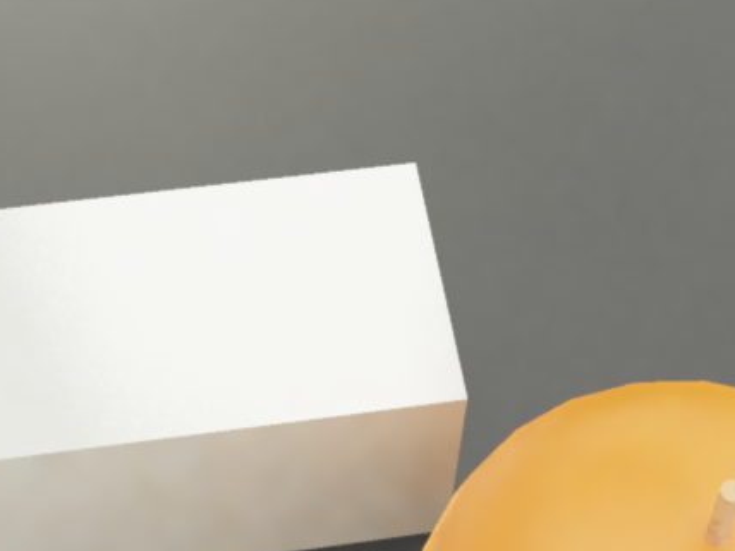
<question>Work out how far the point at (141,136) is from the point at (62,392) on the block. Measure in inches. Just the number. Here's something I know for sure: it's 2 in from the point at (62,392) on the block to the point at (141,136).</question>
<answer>2</answer>
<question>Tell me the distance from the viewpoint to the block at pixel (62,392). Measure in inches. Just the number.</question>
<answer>8.4</answer>
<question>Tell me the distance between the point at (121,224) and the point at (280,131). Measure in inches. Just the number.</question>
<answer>1.6</answer>
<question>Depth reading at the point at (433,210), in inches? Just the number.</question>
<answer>10.1</answer>
